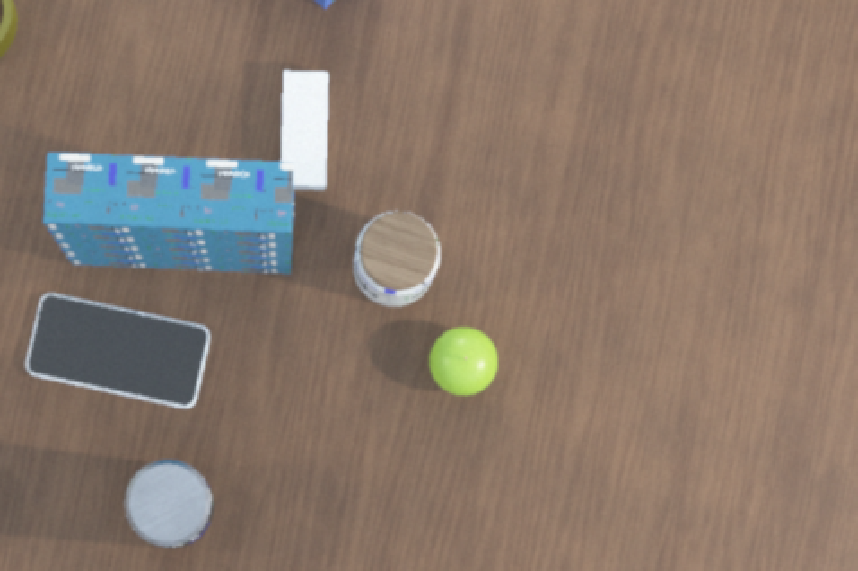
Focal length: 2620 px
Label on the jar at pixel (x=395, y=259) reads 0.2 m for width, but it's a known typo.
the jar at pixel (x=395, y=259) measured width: 0.07 m
